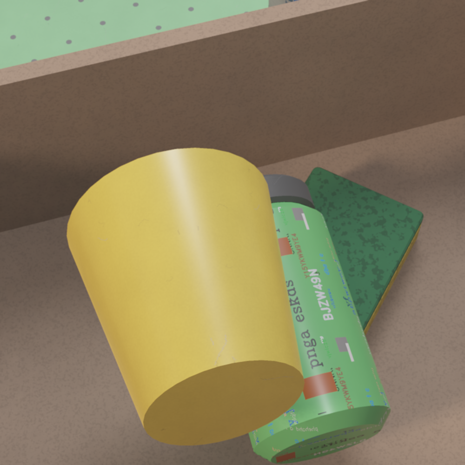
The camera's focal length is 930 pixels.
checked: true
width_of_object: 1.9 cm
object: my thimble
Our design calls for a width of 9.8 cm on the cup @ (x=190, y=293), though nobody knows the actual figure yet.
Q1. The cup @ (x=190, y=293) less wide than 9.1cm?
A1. yes

